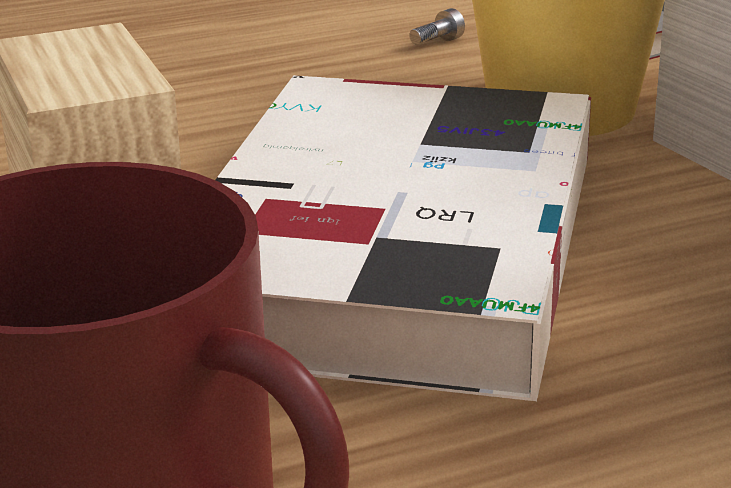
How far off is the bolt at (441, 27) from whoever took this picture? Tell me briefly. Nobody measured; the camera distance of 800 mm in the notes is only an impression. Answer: The camera sees the bolt at (441, 27) at a depth of 696 mm.
